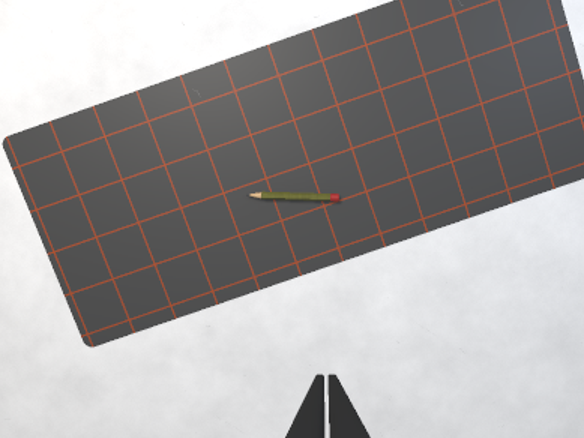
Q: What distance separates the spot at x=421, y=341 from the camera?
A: about 41.1cm
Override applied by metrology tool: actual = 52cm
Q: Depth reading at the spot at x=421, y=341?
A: 52cm
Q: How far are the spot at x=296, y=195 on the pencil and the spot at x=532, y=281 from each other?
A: about 32.2cm
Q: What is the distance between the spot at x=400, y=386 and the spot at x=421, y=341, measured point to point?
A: about 6.6cm
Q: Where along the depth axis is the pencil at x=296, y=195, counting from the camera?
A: about 49.7cm
